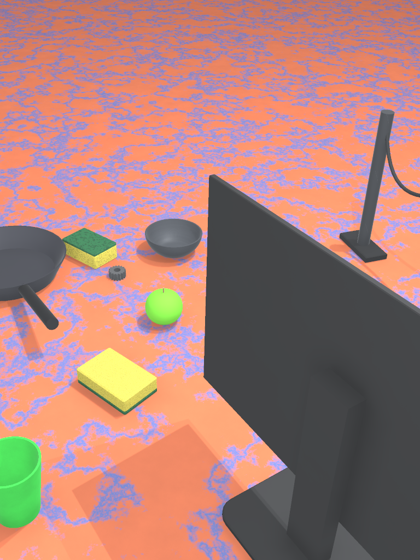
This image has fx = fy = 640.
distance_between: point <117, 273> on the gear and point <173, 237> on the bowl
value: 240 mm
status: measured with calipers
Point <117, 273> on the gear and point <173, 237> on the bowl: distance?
Straight-line distance, point <117, 273> on the gear to point <173, 237> on the bowl: 240 mm.

